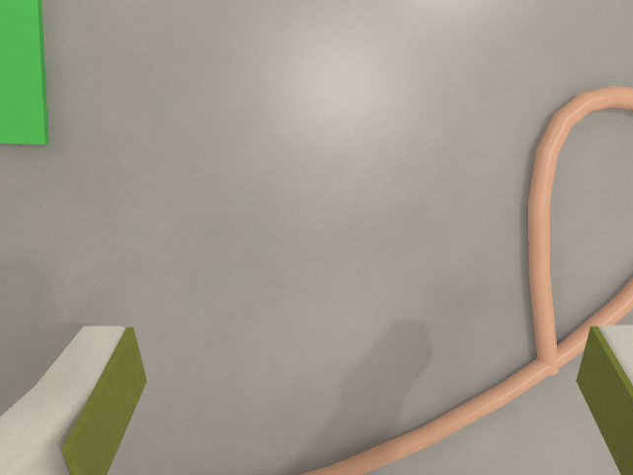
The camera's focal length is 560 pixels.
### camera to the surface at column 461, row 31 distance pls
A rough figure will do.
16 centimetres

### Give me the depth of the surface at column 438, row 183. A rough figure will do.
16 centimetres

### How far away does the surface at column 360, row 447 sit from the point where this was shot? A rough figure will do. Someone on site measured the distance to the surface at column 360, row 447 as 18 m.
Roughly 18 centimetres. The 18 m figure must have the wrong number or unit.

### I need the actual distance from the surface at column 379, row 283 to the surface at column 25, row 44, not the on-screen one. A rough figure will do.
11 centimetres

